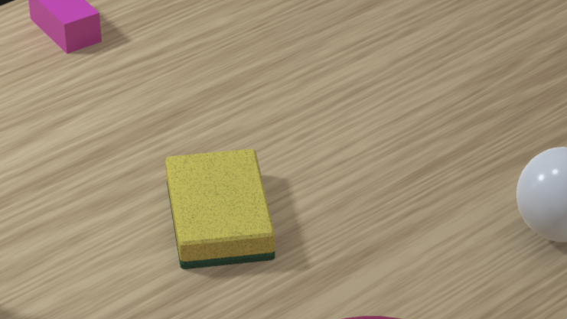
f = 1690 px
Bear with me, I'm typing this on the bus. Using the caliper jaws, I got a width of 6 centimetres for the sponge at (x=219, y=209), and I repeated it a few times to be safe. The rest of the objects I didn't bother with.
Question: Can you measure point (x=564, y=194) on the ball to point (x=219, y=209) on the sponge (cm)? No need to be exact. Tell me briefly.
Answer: I get 22 centimetres.

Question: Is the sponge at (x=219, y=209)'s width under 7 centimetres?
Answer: yes

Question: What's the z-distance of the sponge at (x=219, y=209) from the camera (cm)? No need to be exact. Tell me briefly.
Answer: Depth: 107 centimetres.

